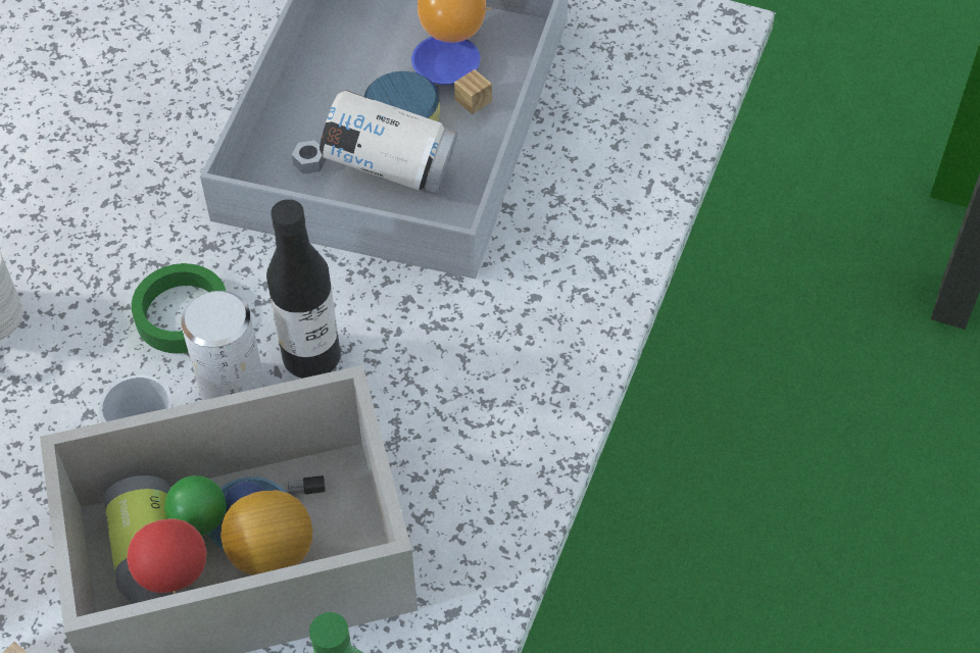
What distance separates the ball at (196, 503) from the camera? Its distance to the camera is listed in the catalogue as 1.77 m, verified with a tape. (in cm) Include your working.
Depth ≈ 177.0 cm (your figure)
There's nothing to calculate: the depth is 177.0 cm.
